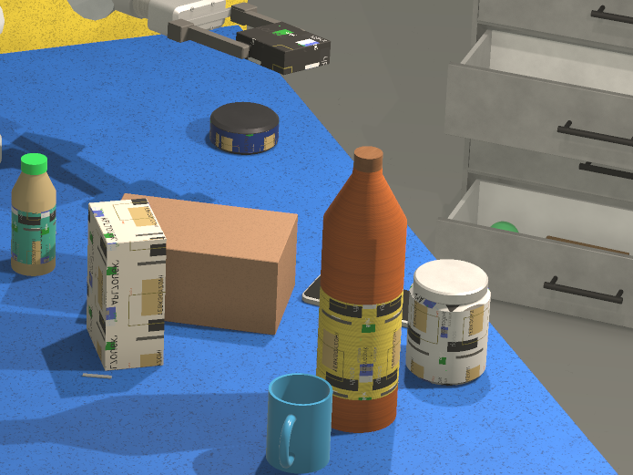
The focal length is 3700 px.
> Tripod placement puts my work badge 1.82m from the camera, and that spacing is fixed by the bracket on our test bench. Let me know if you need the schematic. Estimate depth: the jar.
3.99m
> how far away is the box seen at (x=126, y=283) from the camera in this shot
4.01m
